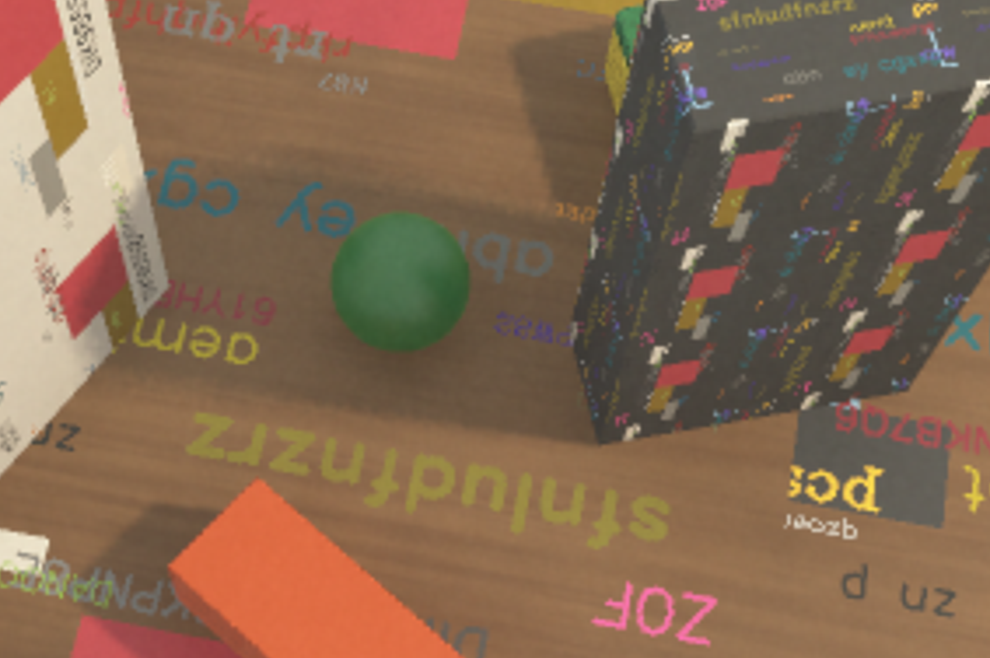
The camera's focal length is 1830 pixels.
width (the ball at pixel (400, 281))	3.8 centimetres
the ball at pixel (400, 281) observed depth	50 centimetres
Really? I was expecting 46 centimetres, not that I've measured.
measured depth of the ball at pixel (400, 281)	50 centimetres
